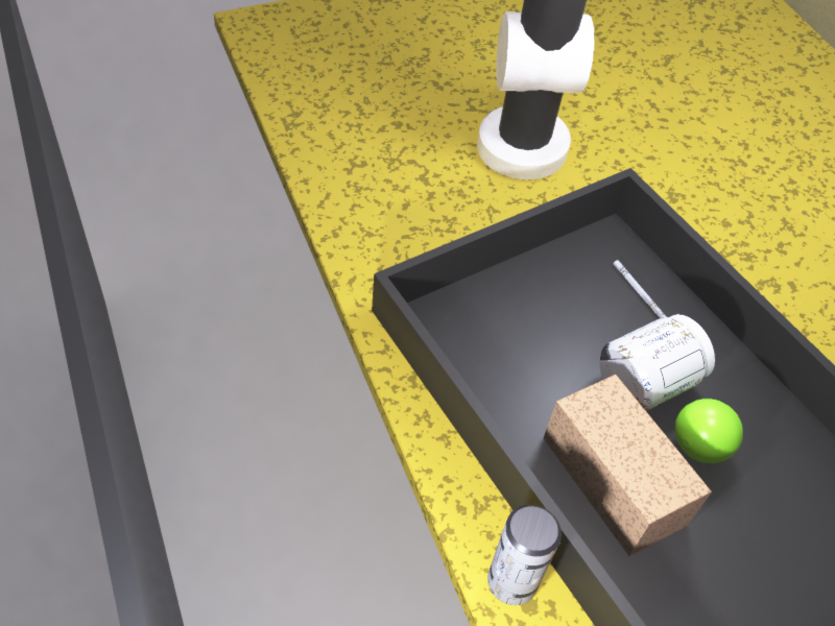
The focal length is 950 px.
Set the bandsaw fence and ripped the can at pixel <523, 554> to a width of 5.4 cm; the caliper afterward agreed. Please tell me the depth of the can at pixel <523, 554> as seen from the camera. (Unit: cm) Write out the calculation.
Real size ≈ 5.4 cm (as stated)
Edge pixels: (498, 543), (547, 566)
Apparent size = √((547 − 498)² + (566 − 543)²) = 54 px
Distance = focal length × real size ÷ apparent size = 950 × 5.4 ÷ 54 = 95.0 cm
